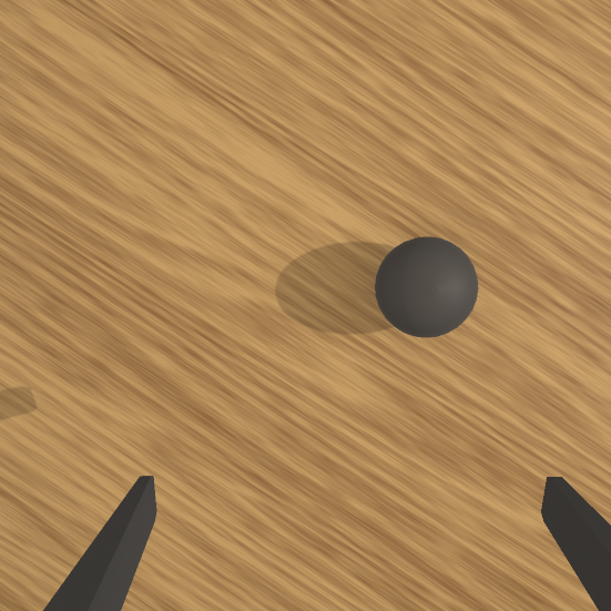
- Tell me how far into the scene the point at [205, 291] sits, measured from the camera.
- about 23.4 cm
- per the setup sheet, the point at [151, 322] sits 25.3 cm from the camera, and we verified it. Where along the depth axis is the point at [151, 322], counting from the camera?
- 25.3 cm
